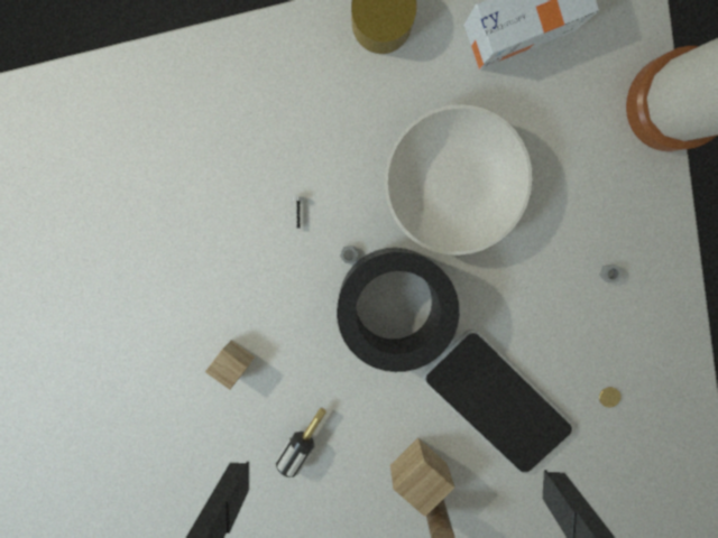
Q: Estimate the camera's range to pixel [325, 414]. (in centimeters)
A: about 45.4 centimeters
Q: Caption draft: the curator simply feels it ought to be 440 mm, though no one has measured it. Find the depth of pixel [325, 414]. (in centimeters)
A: about 45.4 centimeters
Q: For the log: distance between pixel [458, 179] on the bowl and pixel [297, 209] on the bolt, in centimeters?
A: about 15.6 centimeters
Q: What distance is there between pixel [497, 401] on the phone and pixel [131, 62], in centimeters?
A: about 48.2 centimeters
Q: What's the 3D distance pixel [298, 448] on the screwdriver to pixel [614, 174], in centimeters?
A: about 40.8 centimeters
